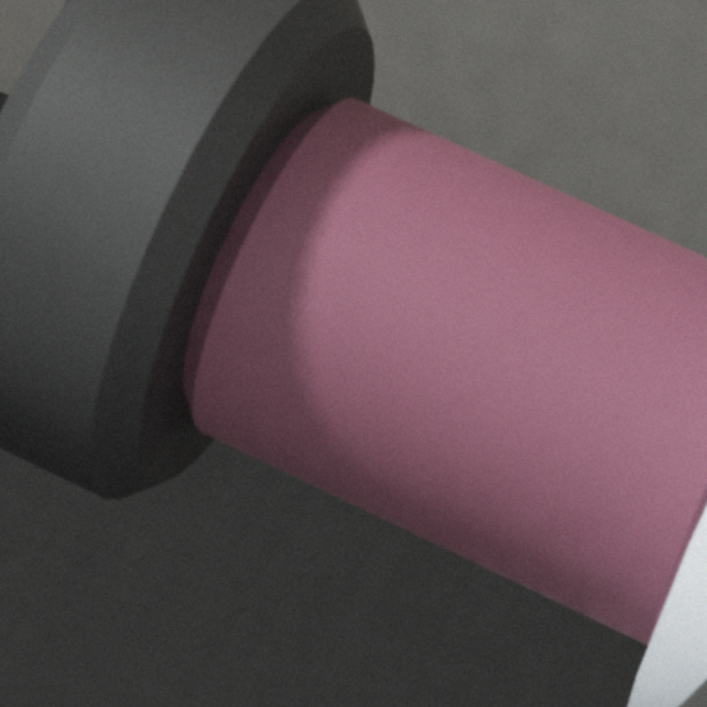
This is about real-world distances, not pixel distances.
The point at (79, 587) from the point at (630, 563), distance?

24.9 cm

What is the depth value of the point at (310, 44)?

51.2 cm

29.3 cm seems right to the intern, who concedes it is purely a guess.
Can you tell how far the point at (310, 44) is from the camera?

51.2 cm

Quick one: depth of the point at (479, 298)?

50.2 cm

